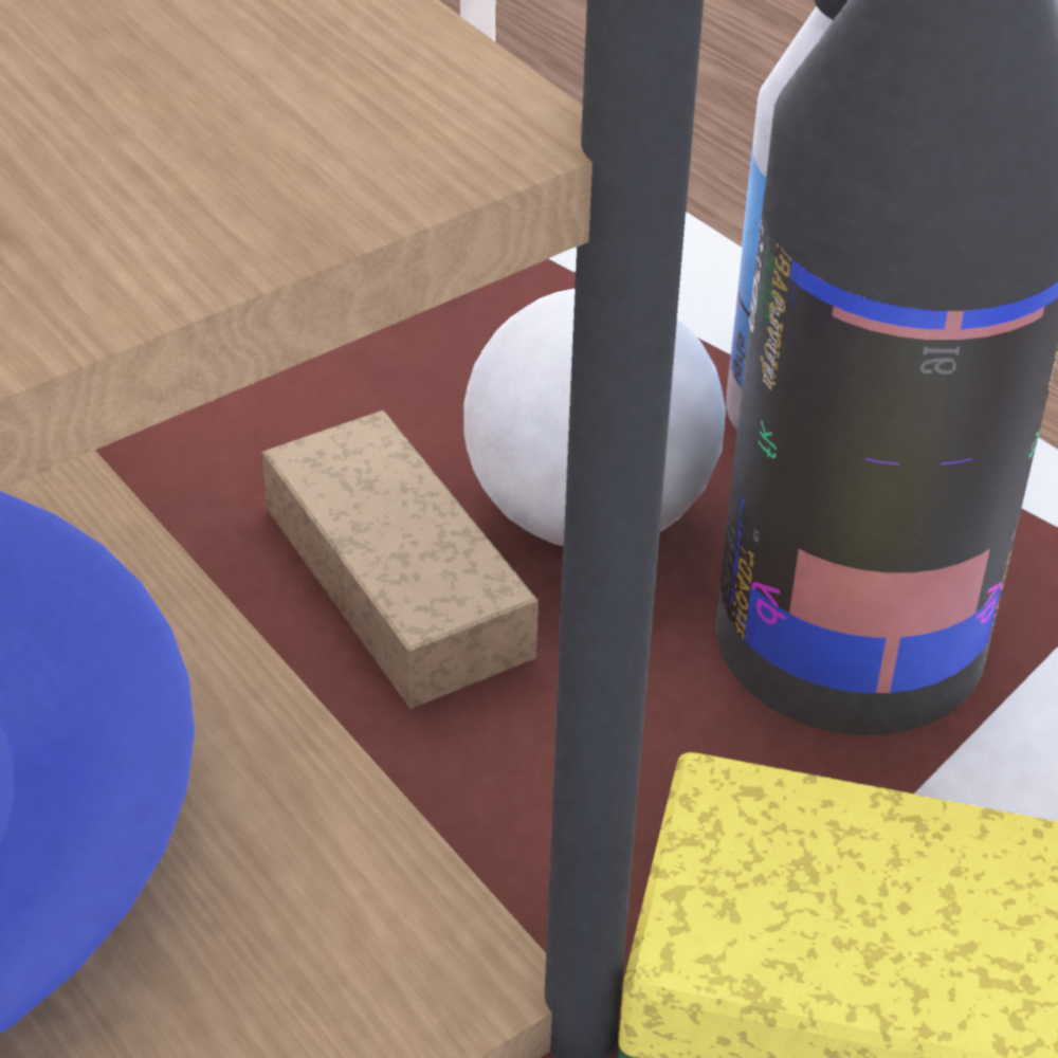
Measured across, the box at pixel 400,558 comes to 40 millimeters.
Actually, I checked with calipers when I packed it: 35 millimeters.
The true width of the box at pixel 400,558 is 35 millimeters.
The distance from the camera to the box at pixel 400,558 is 469 millimeters.
